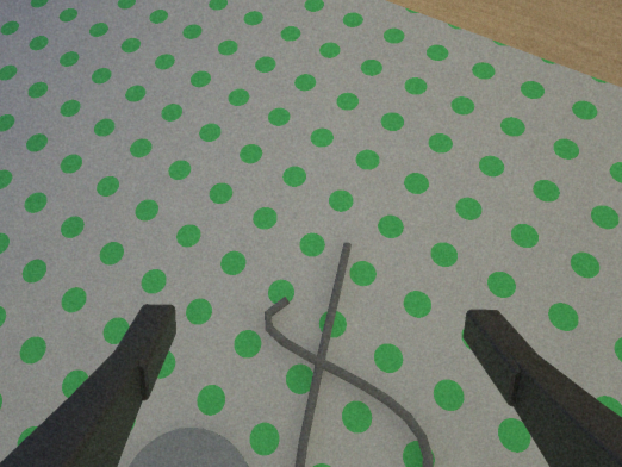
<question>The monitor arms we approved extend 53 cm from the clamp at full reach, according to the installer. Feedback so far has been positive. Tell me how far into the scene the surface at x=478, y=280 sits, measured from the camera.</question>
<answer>36.5 cm</answer>
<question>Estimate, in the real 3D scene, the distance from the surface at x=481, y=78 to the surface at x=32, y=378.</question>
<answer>45.2 cm</answer>
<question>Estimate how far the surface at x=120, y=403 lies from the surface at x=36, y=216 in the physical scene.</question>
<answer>37.6 cm</answer>
